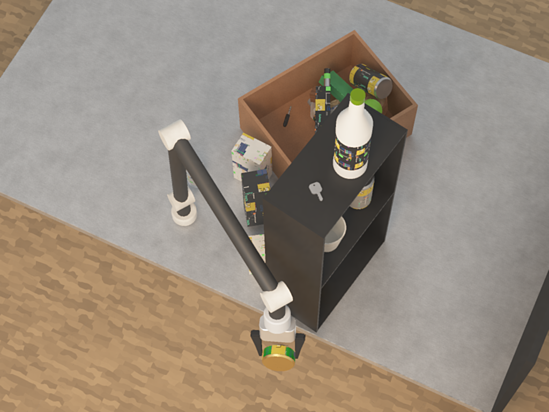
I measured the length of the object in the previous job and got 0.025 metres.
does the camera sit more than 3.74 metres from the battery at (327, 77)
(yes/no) No
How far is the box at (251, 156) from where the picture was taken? 3.05 metres
